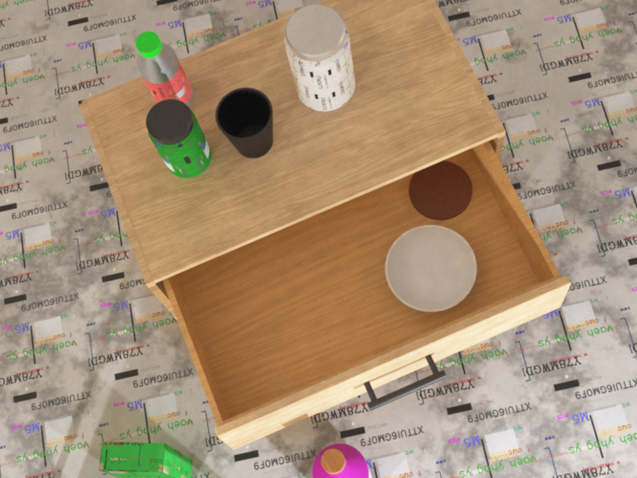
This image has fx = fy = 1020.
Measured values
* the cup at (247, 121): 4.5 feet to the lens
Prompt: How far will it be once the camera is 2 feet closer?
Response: 2.5 feet

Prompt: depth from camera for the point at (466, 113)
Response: 4.5 feet

